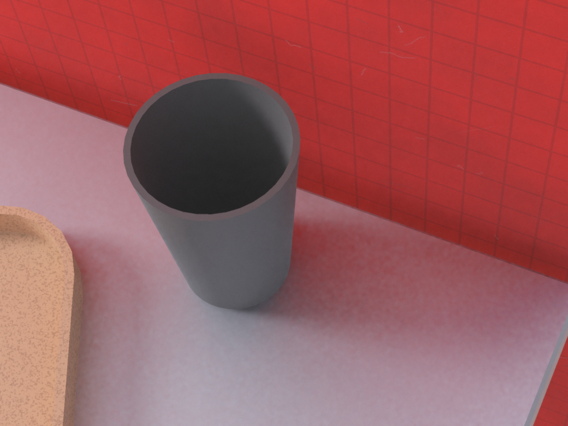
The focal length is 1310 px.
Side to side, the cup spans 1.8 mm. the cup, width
I think there's been a mix-up: it looks like 69 mm, not 1.8 mm.
